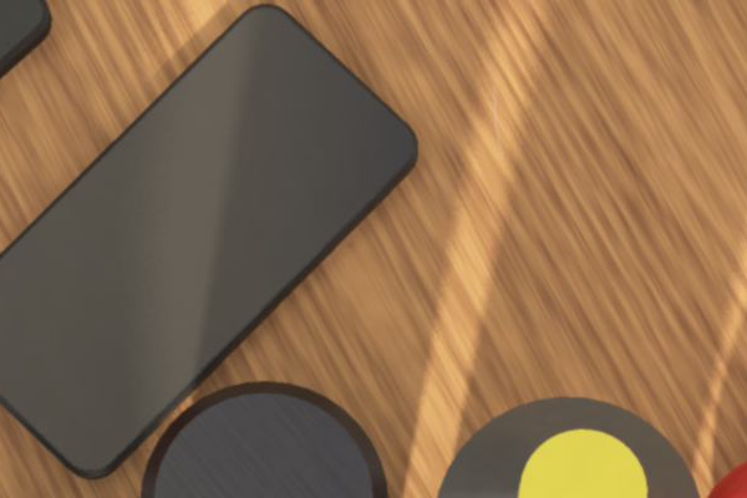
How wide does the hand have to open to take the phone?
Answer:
7.1 cm
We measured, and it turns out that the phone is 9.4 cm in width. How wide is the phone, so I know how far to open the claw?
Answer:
9.4 cm
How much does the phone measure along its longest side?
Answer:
19.4 cm
